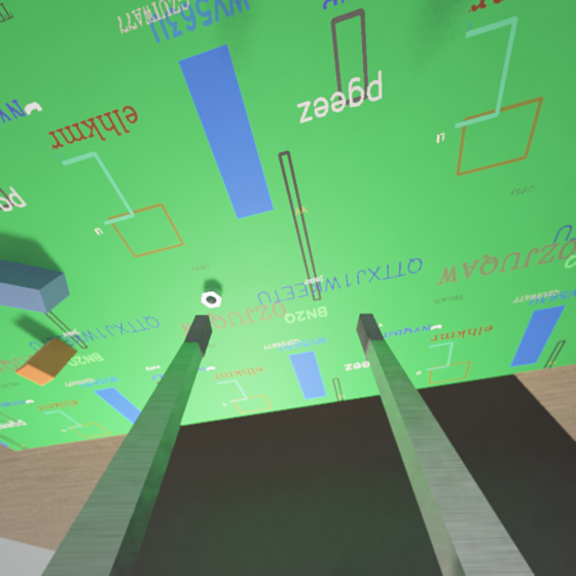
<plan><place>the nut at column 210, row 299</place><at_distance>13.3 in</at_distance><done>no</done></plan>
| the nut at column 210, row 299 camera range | 10.6 in |
